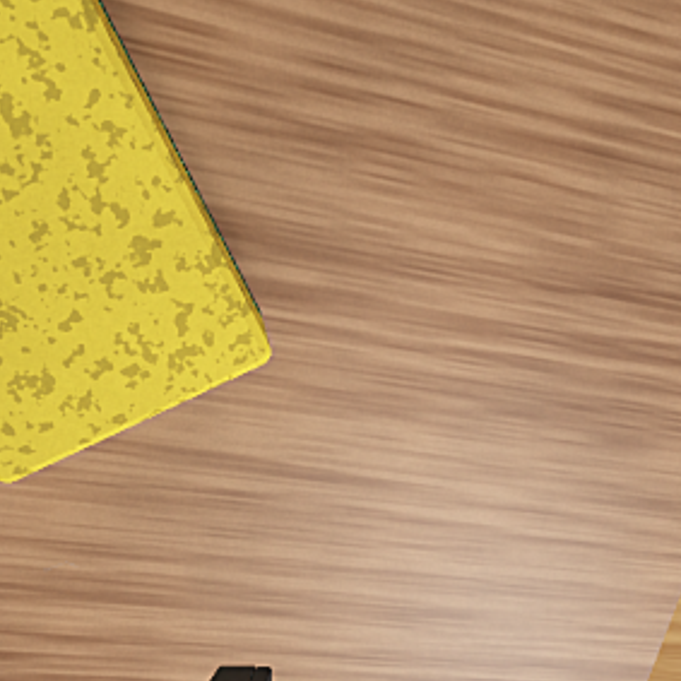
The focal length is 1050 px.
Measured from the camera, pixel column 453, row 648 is 317 mm away.
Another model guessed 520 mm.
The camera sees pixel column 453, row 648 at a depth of 317 mm.
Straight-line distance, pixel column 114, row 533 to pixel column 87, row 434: 50 mm.
